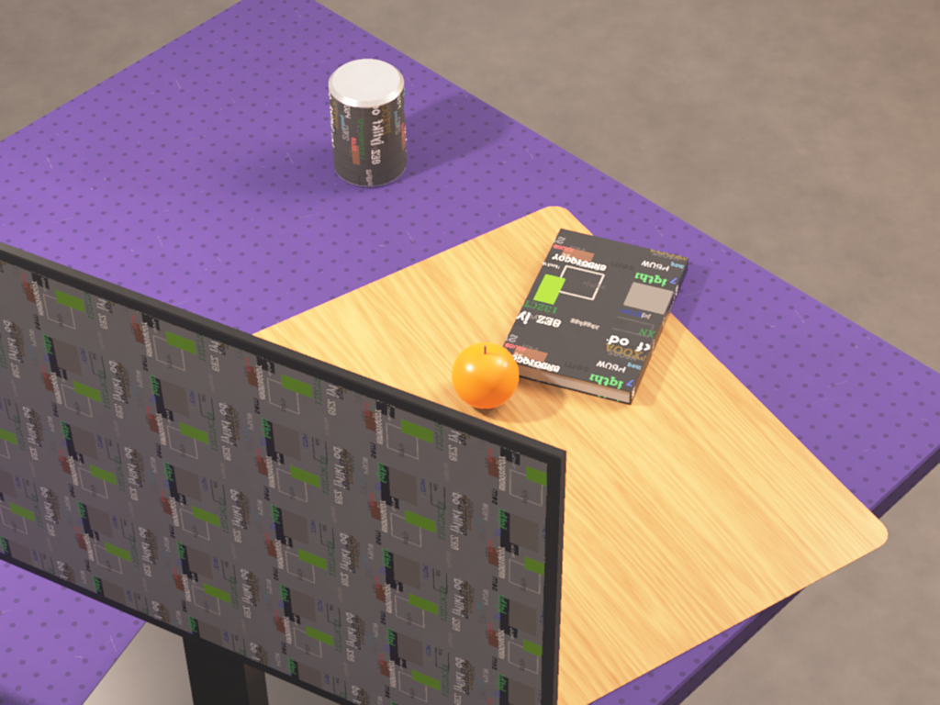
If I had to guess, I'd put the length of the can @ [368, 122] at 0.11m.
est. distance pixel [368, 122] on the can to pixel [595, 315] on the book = 0.3m.
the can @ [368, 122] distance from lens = 2.12m.
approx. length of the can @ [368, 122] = 0.13m.
